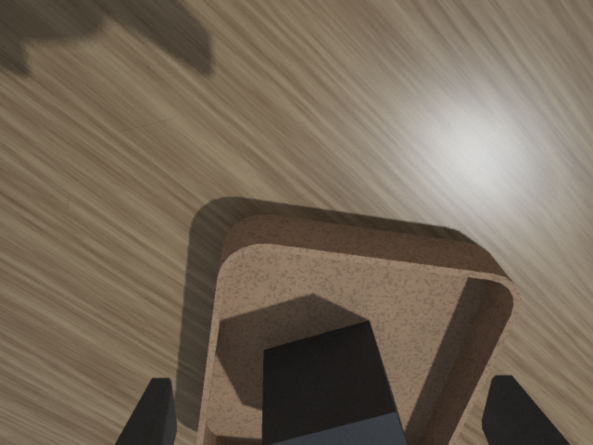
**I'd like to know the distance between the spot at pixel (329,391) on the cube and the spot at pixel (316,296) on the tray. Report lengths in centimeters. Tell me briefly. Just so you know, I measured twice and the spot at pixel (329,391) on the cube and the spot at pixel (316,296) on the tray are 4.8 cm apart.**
4.8cm, as you mentioned.

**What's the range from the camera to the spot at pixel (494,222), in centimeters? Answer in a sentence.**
The camera is 23.3cm from the spot at pixel (494,222).

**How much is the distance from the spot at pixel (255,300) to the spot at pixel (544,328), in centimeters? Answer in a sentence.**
I get 16.5cm.

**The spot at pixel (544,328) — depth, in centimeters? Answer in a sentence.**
The depth is 26.6cm.

